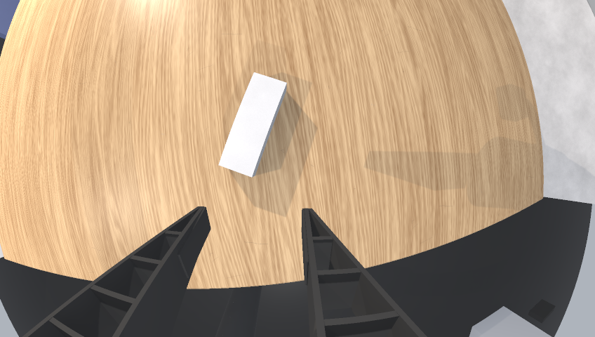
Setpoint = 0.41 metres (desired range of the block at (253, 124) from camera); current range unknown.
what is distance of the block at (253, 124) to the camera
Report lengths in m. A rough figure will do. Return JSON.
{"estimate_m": 0.18}
